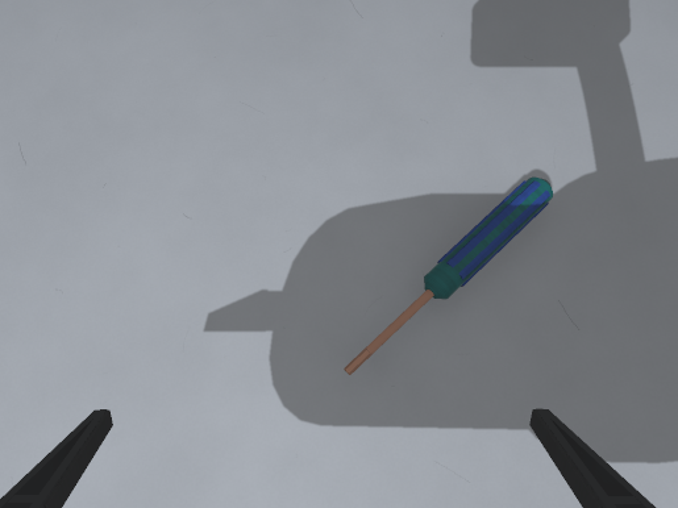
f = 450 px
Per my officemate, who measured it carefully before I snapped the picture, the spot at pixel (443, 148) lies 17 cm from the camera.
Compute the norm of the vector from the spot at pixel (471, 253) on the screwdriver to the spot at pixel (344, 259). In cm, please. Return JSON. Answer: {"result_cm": 4.1}
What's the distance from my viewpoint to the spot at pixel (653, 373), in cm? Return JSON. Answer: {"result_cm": 14.4}
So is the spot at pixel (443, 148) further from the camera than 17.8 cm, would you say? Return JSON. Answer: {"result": false}
